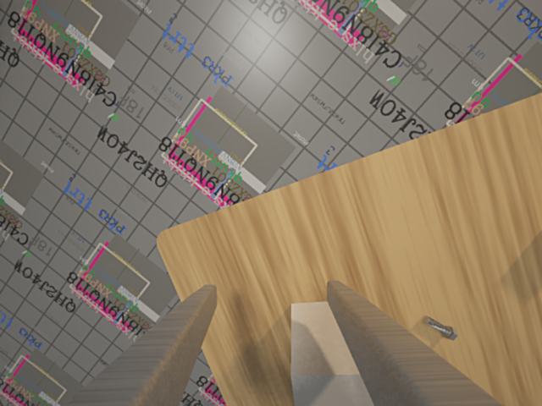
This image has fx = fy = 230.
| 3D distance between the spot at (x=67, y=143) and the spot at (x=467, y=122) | 319 mm |
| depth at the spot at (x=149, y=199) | 198 mm |
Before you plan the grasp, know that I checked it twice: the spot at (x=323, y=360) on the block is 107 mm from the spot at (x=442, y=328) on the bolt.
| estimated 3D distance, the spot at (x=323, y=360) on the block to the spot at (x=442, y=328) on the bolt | 107 mm |
